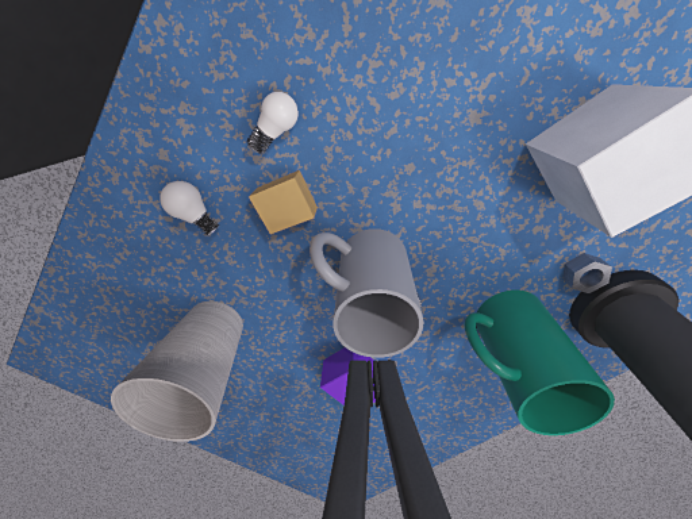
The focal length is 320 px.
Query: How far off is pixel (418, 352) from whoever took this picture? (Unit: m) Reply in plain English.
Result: Pixel (418, 352) sits about 0.38 m away.
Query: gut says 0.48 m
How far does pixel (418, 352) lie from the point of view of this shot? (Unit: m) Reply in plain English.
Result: 0.38 m.
